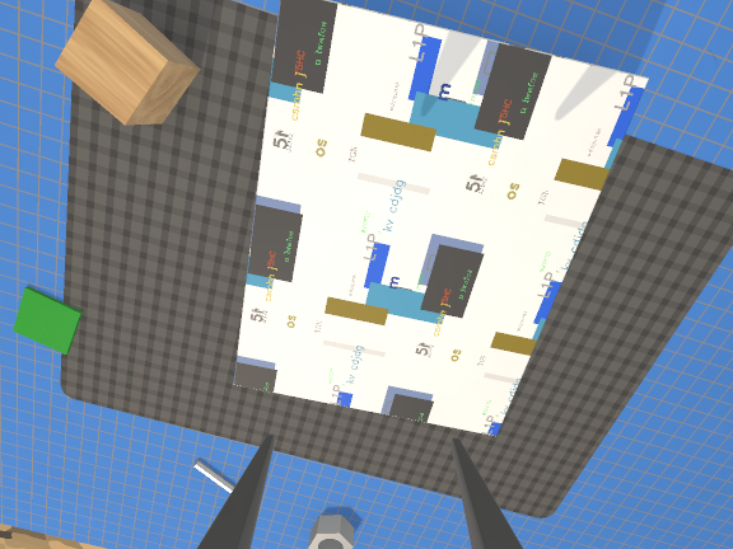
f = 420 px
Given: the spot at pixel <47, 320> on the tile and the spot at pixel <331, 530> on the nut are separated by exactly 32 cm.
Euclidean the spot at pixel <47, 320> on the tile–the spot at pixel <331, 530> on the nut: 32 cm.
